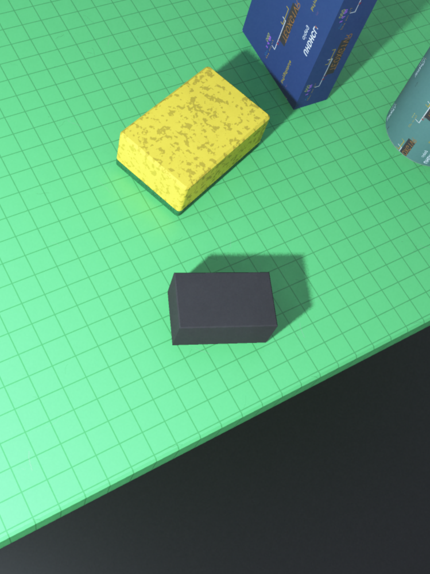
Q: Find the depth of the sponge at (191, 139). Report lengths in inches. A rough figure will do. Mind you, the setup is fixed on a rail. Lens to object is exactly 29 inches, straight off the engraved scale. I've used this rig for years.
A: That's given as 29 inches.
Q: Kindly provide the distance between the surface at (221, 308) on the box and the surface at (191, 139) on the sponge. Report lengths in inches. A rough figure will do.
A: I get 7 inches.
